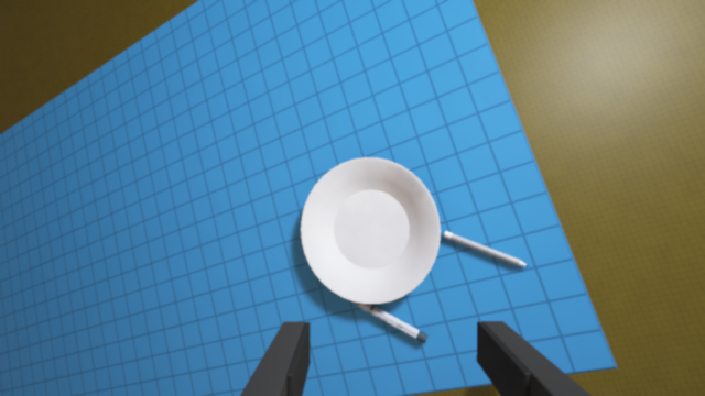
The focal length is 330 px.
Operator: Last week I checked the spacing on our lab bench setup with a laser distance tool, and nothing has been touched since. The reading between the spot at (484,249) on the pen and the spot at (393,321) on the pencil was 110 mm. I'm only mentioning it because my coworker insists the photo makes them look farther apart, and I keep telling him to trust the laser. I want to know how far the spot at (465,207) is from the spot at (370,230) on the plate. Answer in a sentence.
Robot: It comes to 95 mm.
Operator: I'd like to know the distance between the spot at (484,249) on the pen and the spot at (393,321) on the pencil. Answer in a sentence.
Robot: It comes to 110 mm.
